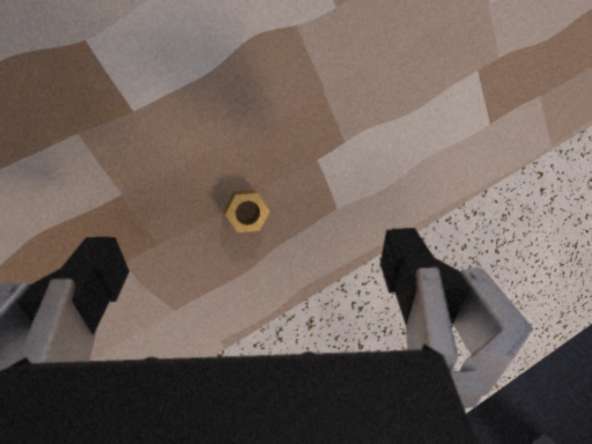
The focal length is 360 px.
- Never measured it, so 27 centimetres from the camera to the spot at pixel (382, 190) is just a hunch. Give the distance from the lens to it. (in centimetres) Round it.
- 21 centimetres
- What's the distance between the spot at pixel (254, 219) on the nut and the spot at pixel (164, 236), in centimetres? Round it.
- 5 centimetres
